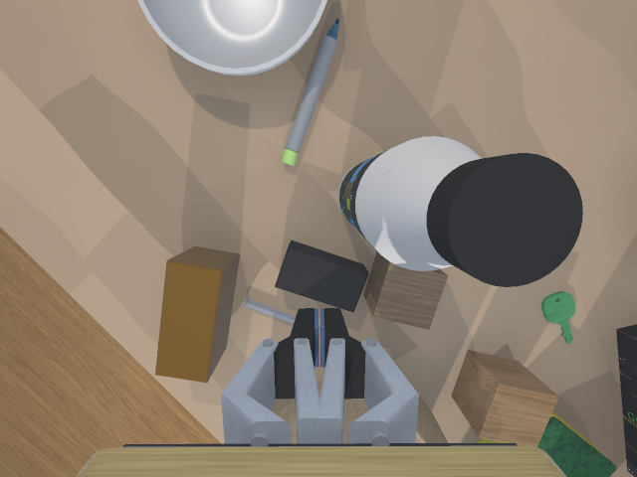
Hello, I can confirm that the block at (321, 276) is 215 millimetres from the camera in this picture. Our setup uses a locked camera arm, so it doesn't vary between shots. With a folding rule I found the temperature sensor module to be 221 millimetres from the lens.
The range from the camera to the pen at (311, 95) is 209 millimetres.
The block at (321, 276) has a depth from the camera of 215 millimetres.
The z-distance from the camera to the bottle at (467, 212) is 65 millimetres.
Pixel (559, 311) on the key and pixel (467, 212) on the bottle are 258 millimetres apart.
